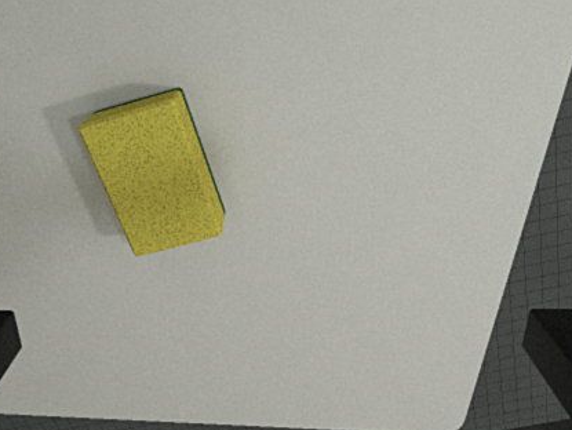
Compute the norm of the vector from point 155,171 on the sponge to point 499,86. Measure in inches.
around 8.1 in
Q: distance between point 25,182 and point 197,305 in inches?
around 5.5 in
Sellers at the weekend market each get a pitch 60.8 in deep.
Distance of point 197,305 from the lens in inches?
around 14.3 in
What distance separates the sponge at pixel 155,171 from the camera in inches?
around 11.2 in
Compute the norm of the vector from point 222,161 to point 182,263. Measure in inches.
around 3.1 in
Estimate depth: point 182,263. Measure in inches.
around 13.7 in
